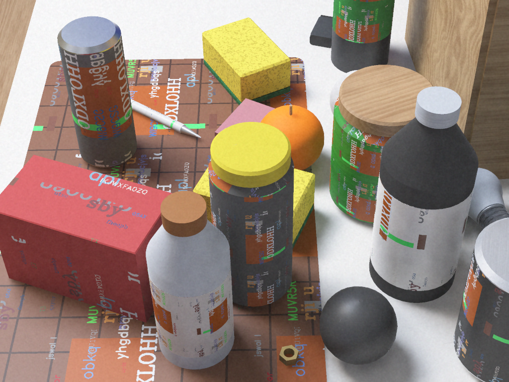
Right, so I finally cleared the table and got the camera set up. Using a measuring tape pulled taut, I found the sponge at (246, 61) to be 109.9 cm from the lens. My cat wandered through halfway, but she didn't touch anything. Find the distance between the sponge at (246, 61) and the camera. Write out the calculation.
Depth ≈ 109.9 cm (from the question)
So the depth is 109.9 cm.
